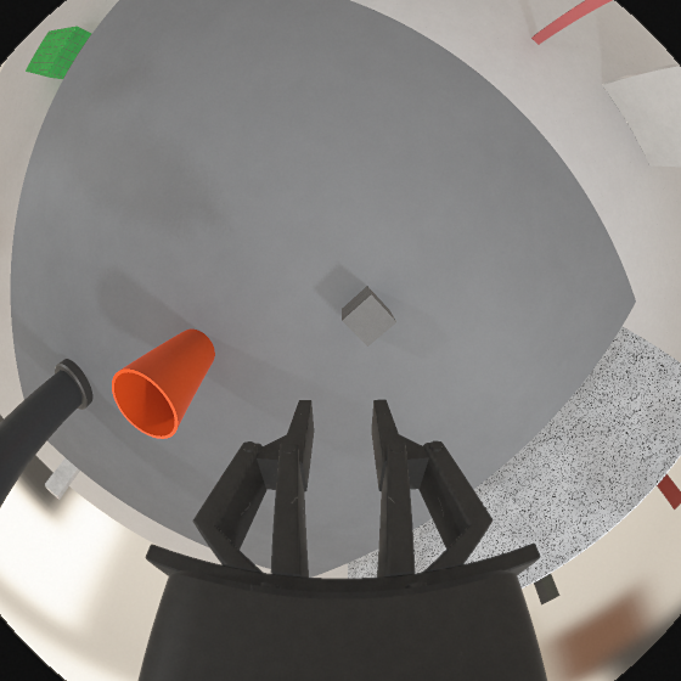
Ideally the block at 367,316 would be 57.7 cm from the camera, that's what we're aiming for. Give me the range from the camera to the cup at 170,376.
18.7 cm
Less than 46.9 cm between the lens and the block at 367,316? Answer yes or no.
yes
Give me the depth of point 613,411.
31.8 cm
